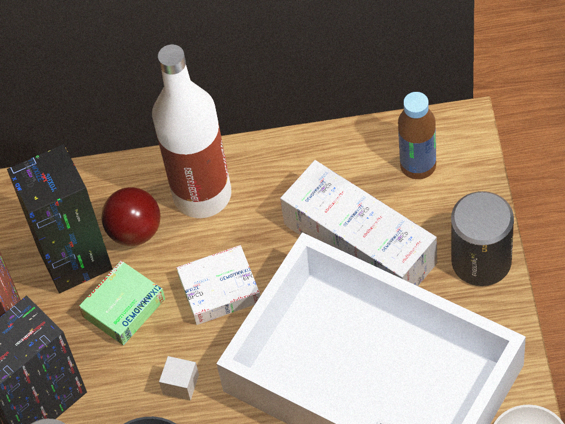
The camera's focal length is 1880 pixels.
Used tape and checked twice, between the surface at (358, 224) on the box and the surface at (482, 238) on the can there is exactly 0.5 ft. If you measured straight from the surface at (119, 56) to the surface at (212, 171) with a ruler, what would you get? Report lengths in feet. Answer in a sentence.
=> Going straight from the surface at (119, 56) to the surface at (212, 171) covers 1 ft.
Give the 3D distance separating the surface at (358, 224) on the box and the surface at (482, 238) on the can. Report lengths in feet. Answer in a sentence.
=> Measured point to point, the surface at (358, 224) on the box and the surface at (482, 238) on the can are 0.5 ft apart.
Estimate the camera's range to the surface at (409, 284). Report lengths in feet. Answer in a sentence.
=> The surface at (409, 284) is at a depth of 6.9 ft.
